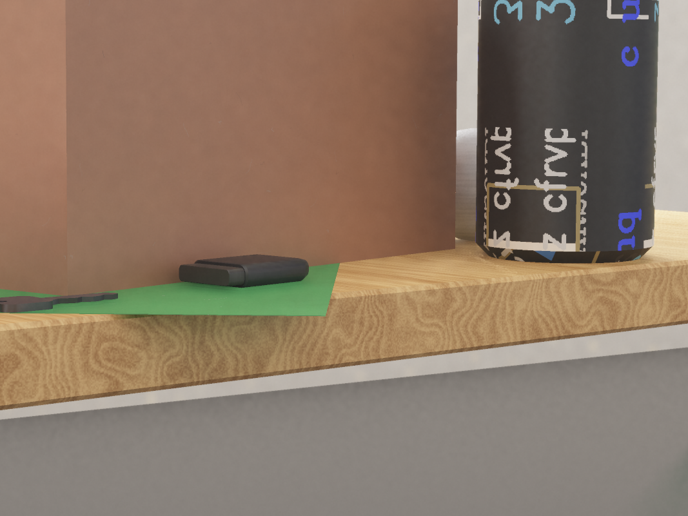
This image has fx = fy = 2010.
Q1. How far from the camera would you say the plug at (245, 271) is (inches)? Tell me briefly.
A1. Close to 31.4 inches.

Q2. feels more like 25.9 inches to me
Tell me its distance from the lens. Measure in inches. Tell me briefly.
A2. About 31.4 inches.

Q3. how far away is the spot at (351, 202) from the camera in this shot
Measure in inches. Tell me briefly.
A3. Close to 35.7 inches.

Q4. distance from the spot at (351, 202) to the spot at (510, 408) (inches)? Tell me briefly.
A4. Estimated: 137.7 inches.

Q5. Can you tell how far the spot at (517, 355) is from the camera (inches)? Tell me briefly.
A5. It's roughly 196.5 inches from the lens.

